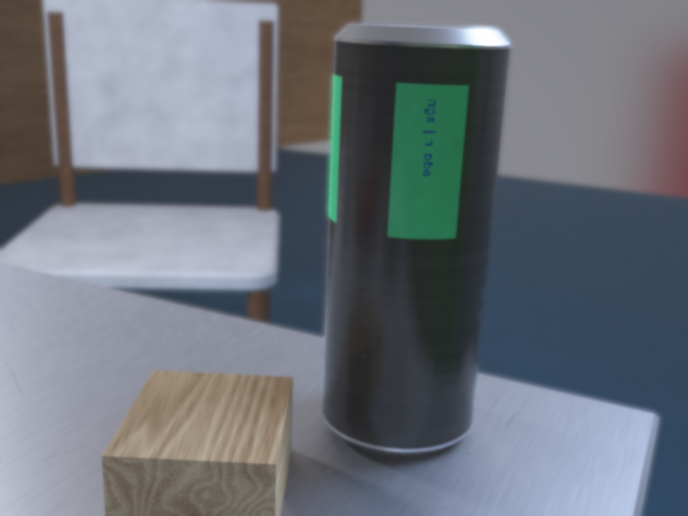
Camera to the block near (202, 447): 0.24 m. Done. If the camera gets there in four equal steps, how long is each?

0.06 m

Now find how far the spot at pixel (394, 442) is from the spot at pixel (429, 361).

0.035 m

